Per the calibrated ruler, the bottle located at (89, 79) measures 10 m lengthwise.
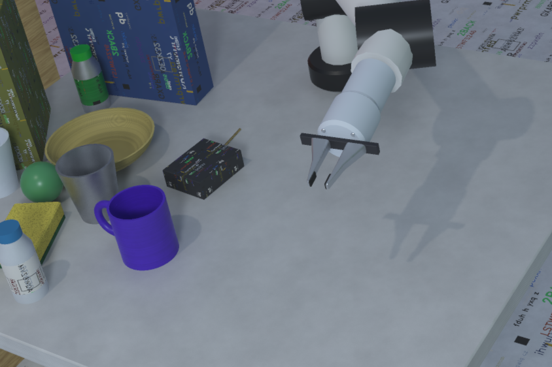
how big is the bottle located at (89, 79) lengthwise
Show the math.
10 m can't be right, so I'll go by the picture.
Depth: about 161.0 cm
Opposite edges: (78, 45), (98, 110)
Apparent size = sqrt((98 - 78)^2 + (110 - 45)^2) = 68 px
Focal length: about 1070 px
Physical size = depth * apparent size / focal length = 161.0 * 68 / 1070 = 10.2 cm
